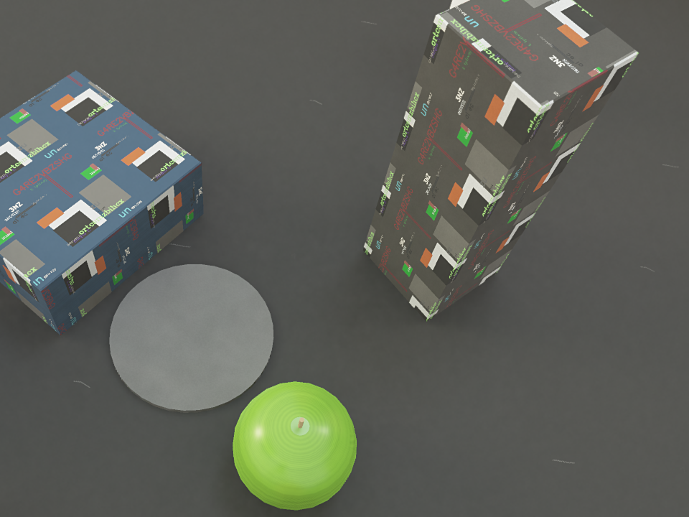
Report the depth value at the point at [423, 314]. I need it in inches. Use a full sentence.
Along the camera's viewing axis, the point at [423, 314] is 19.1 inches out.
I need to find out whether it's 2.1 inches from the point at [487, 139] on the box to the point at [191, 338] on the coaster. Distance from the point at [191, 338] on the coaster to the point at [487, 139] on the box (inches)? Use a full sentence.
Measured point to point, the point at [487, 139] on the box and the point at [191, 338] on the coaster are 9 inches apart.
